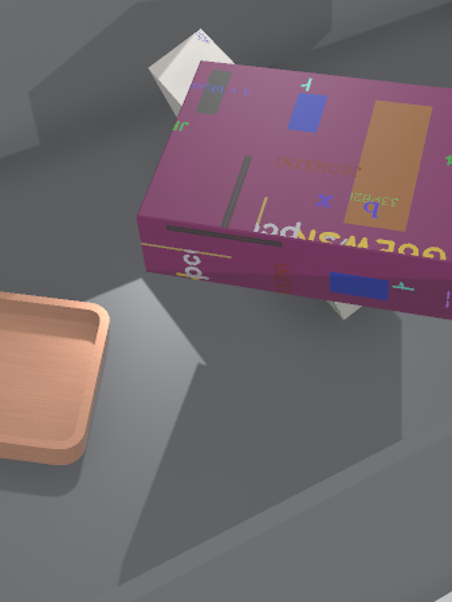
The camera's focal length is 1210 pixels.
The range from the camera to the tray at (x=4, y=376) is 680 mm.
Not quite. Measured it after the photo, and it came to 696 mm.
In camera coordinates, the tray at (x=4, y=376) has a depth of 696 mm.
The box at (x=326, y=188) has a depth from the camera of 611 mm.
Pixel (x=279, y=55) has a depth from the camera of 902 mm.
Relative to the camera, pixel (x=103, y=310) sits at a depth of 717 mm.
